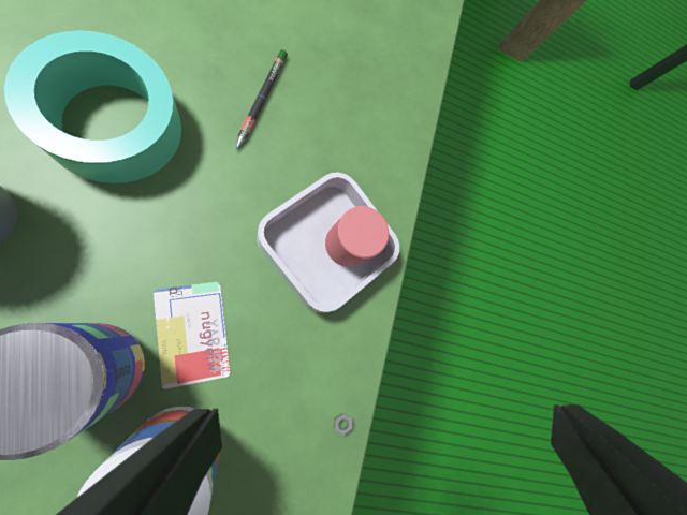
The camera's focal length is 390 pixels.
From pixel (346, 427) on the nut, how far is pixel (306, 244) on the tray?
18.2 cm.
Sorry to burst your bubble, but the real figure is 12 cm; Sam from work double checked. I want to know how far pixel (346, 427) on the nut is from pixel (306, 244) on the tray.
12 cm.
